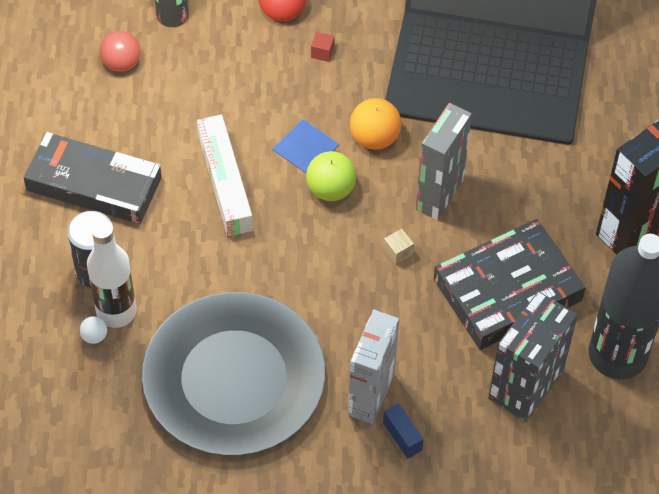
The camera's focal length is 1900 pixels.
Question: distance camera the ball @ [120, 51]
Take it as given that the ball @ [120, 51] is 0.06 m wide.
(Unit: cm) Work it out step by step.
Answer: True size: about 6.0 cm (your figure)
Opposite edges: (100, 51), (140, 51)
Apparent size = 140 - 100 = 40 px
Distance from the camera = focal length * true size / apparent size = 1900 * 6.0 / 40 = 285.0 cm
